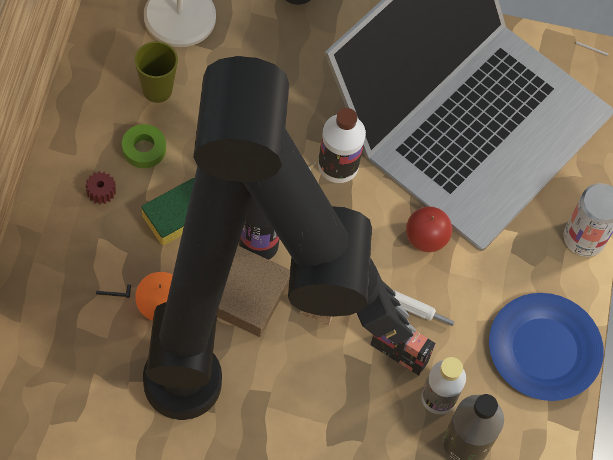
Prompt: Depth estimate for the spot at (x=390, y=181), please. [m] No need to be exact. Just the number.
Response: 2.3

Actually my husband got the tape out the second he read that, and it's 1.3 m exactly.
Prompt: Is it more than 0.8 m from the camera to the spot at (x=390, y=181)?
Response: Yes

